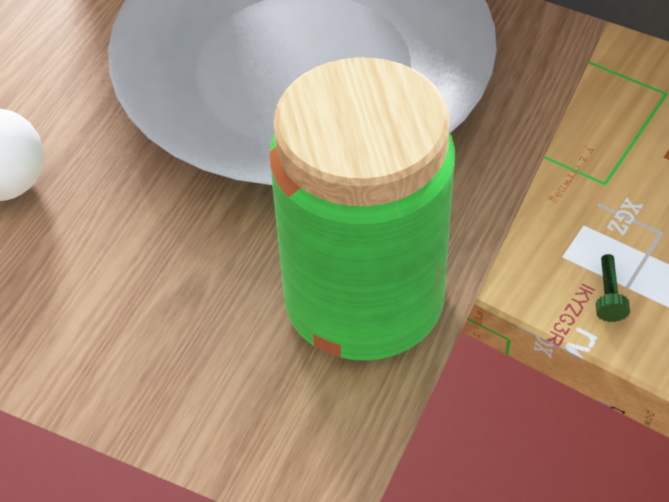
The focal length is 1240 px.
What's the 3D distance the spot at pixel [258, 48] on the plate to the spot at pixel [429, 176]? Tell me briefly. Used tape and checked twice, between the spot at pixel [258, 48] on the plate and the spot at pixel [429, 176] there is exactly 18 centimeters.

18 centimeters

